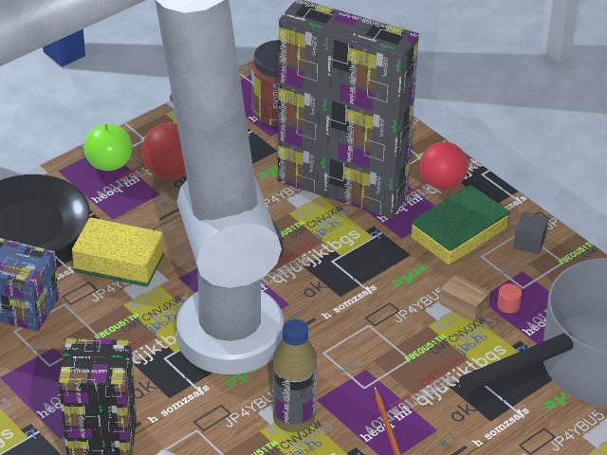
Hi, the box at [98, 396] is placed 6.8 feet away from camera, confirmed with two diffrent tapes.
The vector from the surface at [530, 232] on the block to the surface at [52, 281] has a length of 2.1 feet.
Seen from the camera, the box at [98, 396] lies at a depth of 6.8 feet.
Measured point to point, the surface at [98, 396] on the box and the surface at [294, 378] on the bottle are 0.8 feet apart.
